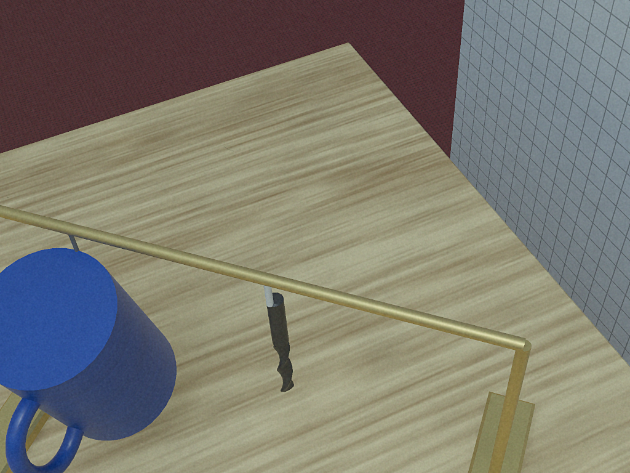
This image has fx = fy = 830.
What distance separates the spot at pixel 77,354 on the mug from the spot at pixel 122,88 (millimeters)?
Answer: 2033 millimetres
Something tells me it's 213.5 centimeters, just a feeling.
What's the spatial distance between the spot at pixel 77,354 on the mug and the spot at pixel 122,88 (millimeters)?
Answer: 2033 millimetres
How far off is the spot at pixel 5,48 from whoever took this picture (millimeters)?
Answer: 2502 millimetres
